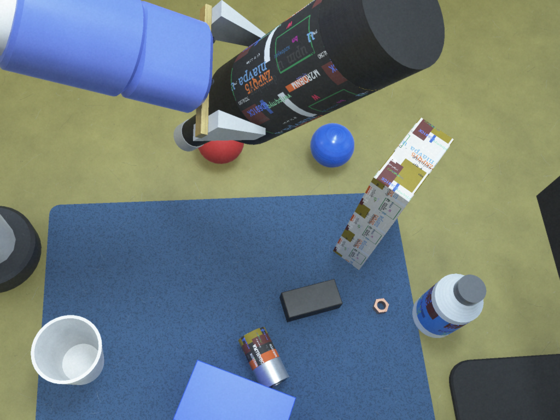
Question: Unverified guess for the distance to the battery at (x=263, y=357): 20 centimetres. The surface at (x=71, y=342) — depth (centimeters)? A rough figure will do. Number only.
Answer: 64

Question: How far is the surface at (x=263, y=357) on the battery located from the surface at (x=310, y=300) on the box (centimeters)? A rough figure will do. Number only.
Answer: 9

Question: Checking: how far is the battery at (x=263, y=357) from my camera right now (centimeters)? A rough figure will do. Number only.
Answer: 64

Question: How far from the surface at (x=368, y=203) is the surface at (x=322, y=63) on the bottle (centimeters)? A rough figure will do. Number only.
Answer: 23

